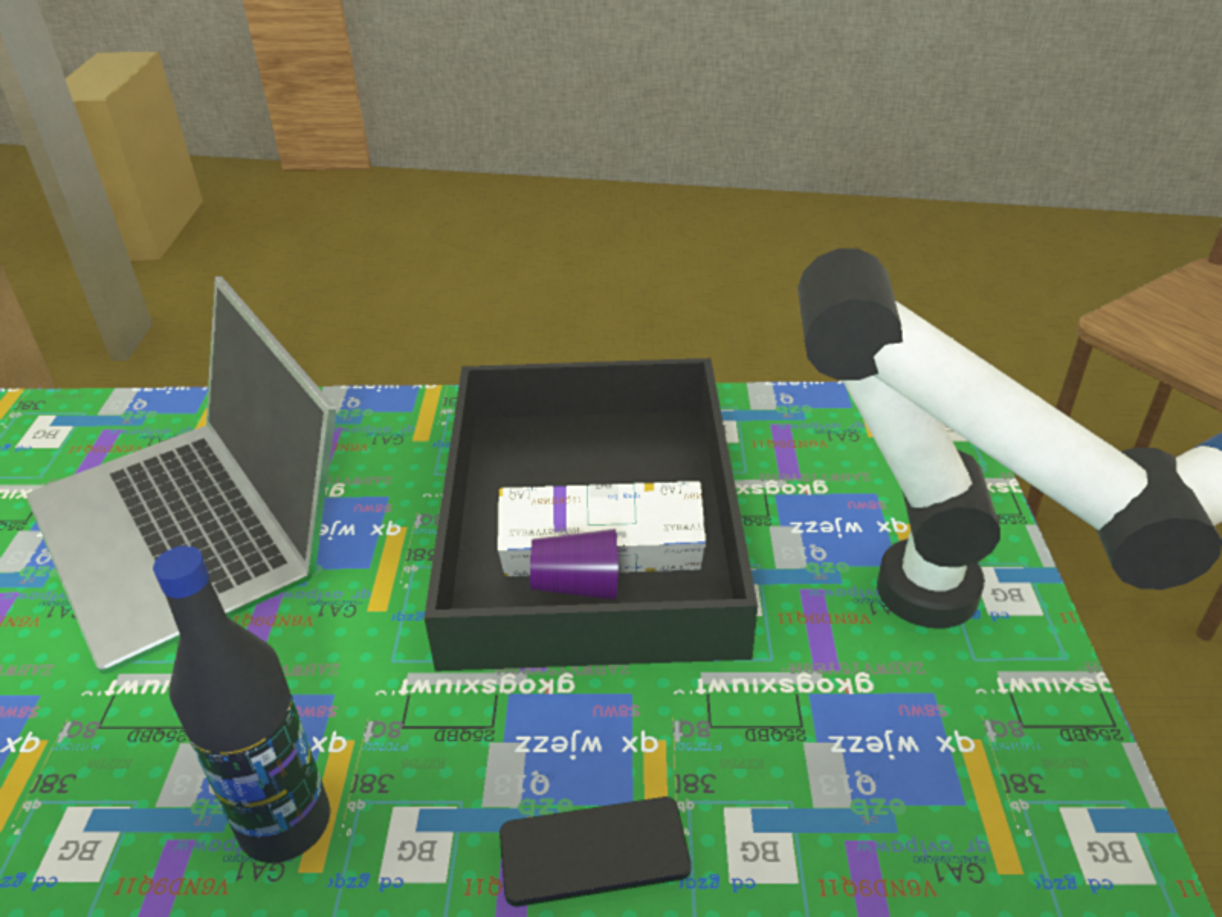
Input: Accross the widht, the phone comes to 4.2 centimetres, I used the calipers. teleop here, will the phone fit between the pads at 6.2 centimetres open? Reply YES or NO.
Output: YES.
